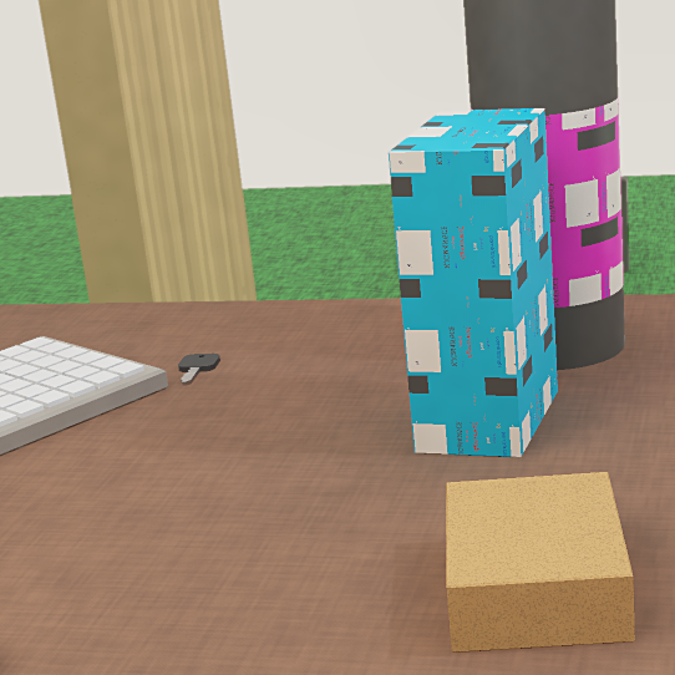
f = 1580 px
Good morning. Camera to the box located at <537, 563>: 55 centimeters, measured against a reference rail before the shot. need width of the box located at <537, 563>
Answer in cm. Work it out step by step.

Depth ~ 55.0 cm (given)
Endpoints: (446, 567), (628, 556)
Apparent size = sqrt((628 - 446)**2 + (567 - 556)**2) = 182 px
True size = depth * apparent size / focal length = 55.0 * 182 / 1580 = 6.3 cm
